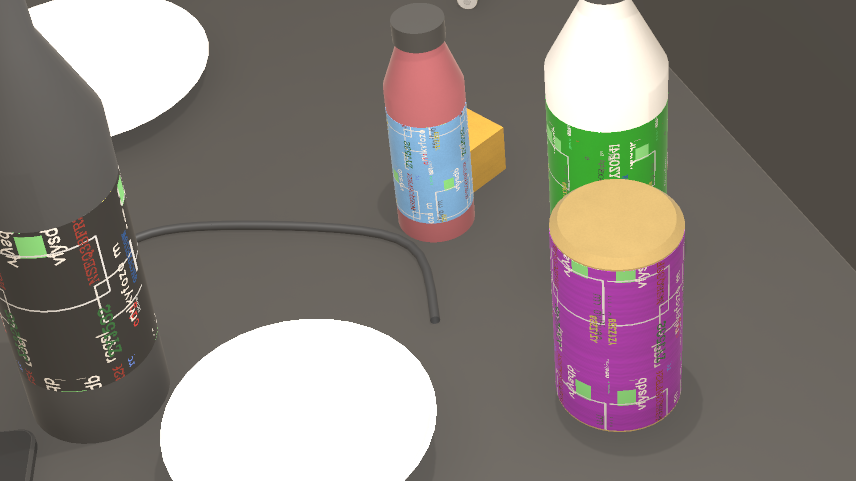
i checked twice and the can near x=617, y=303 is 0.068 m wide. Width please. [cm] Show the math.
Real size ≈ 6.8 cm (your figure)
So the width is 6.8 cm.
